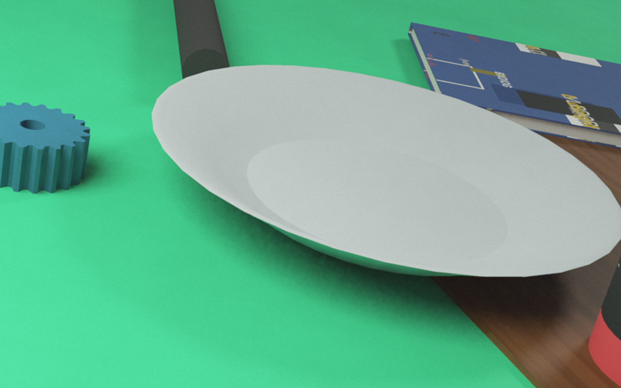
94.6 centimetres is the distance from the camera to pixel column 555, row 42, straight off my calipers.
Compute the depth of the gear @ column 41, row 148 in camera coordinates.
The distance between the lens and the gear @ column 41, row 148 is 47.8 centimetres.
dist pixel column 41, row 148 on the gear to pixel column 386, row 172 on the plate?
The vector from pixel column 41, row 148 on the gear to pixel column 386, row 172 on the plate has a length of 18.7 centimetres.
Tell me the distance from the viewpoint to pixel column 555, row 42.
The camera is separated from pixel column 555, row 42 by 94.6 centimetres.
